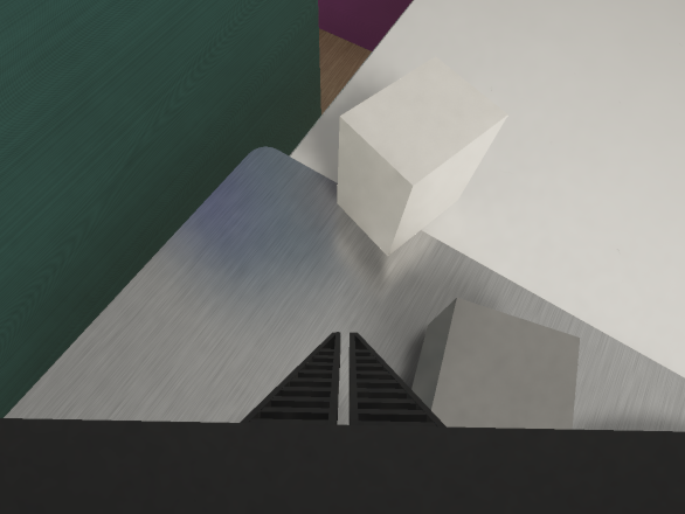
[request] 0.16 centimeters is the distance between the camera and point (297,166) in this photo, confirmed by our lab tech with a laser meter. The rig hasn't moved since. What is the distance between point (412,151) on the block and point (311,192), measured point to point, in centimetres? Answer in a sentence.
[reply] That's roughly 10.2 centimeters.
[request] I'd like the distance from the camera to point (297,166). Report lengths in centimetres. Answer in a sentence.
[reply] That 0.16 centimeters doesn't fit this picture. I'd estimate 27.5 centimeters.
